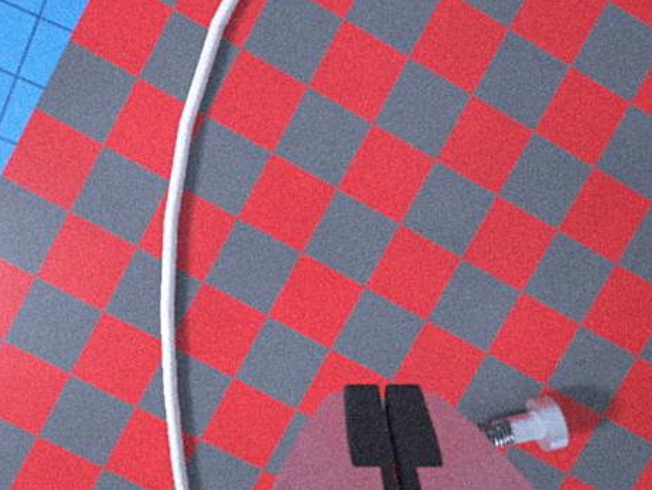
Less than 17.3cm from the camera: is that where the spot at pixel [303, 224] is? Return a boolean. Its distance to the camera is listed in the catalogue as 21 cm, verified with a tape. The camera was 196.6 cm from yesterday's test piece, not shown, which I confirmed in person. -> False
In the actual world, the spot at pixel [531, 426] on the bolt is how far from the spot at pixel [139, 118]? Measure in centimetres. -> 19.9cm
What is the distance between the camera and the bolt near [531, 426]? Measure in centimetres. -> The depth is 20.5cm.
